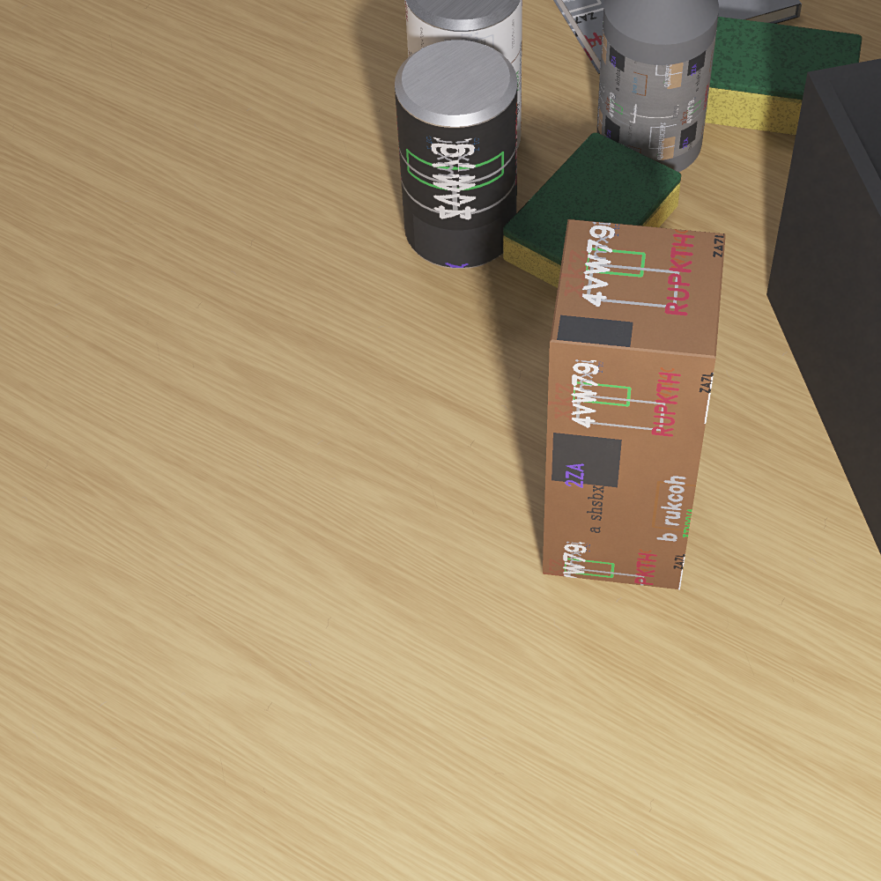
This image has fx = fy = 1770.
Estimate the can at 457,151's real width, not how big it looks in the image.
64 millimeters
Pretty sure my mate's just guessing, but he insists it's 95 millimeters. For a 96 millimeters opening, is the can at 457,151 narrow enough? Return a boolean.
true
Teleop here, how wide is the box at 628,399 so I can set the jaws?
70 millimeters
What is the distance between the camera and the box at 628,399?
776 millimeters
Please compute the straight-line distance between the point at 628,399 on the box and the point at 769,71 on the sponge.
371 millimeters
